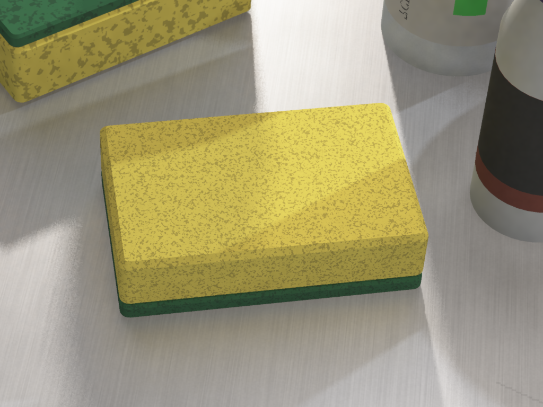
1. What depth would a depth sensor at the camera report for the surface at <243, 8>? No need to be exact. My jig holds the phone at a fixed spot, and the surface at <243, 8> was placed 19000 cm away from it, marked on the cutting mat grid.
It looks closer to 67 cm, so I'd double-check that 19000 cm.
